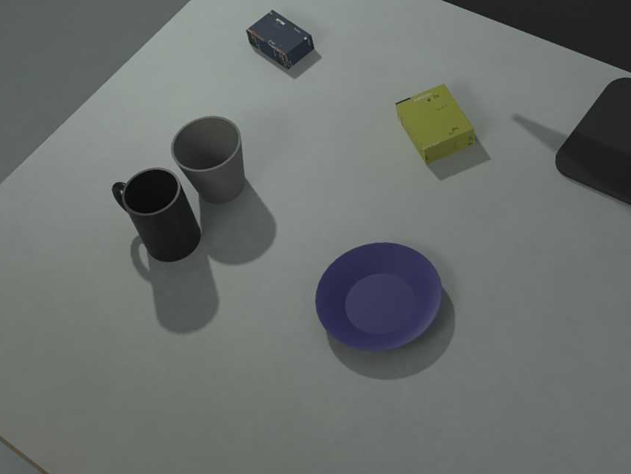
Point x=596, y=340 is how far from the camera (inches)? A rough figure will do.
Approximately 46 inches
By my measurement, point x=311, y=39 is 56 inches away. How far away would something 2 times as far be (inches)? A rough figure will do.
112 inches
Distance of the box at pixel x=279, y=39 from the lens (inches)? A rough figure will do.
Approximately 56 inches
